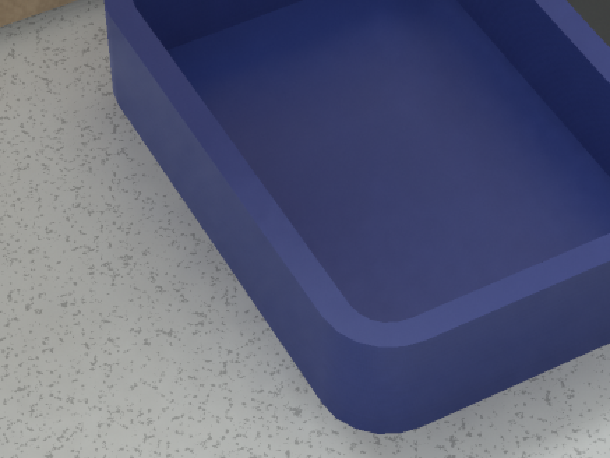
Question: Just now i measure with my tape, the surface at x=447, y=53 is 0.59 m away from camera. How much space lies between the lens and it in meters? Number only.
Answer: 0.59

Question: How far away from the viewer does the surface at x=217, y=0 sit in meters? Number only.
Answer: 0.588

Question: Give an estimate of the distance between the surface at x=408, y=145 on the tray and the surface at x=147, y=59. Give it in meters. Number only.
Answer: 0.071

